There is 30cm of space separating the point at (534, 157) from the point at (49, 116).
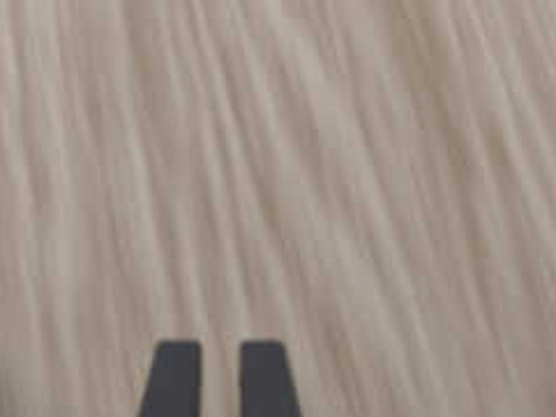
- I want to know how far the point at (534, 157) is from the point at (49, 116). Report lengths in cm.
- 30cm
